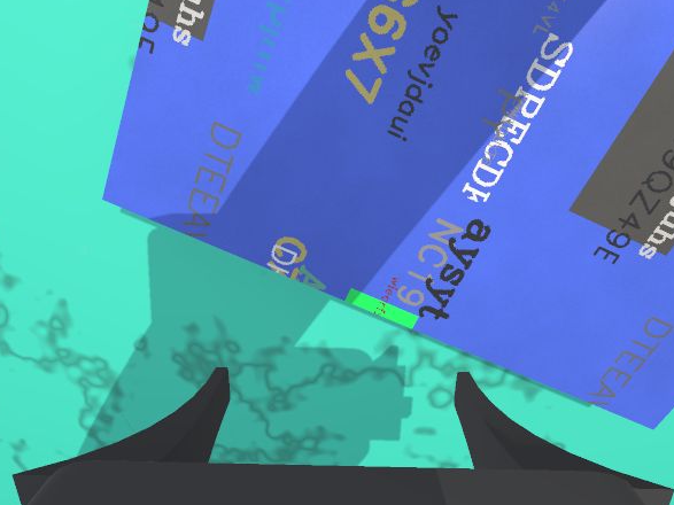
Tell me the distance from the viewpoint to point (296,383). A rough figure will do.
~18 cm.
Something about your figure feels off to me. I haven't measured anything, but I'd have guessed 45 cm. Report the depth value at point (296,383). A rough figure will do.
~18 cm.
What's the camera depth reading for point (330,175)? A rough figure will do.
~12 cm.
